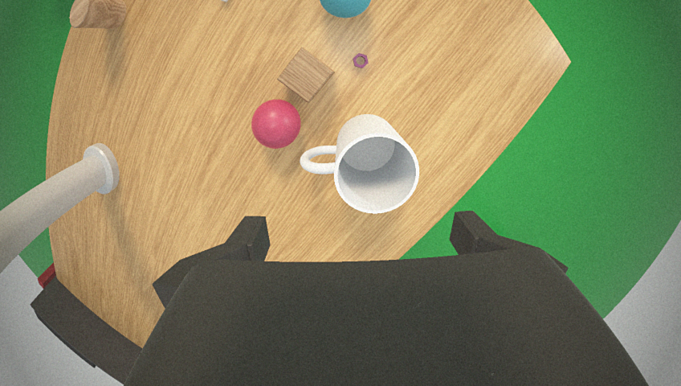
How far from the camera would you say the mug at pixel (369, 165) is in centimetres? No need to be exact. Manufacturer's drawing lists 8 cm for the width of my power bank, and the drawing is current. 34
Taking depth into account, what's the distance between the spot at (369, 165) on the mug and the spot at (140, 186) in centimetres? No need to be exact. 37
